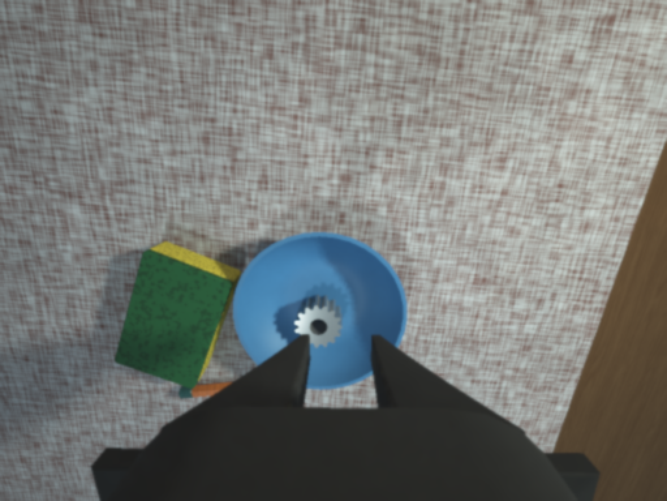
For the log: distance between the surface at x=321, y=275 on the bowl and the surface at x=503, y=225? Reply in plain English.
Between the surface at x=321, y=275 on the bowl and the surface at x=503, y=225, the distance is 142 millimeters.
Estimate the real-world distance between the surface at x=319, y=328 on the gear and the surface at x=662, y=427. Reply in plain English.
The distance from the surface at x=319, y=328 on the gear to the surface at x=662, y=427 is 1820 millimeters.
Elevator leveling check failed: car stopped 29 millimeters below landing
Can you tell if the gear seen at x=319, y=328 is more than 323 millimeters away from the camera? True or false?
False.
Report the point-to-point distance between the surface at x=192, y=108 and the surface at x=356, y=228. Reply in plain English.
Going straight from the surface at x=192, y=108 to the surface at x=356, y=228 covers 140 millimeters.
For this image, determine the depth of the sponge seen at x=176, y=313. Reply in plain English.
The sponge seen at x=176, y=313 is at a depth of 221 millimeters.
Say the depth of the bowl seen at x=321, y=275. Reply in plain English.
The depth of the bowl seen at x=321, y=275 is 238 millimeters.
